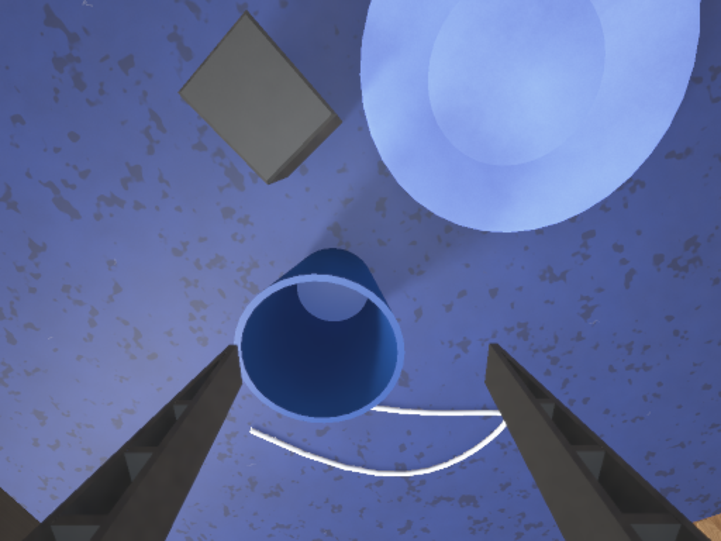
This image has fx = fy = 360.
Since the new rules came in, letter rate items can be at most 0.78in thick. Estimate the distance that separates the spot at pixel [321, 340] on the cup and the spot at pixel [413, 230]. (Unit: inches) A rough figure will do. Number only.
3
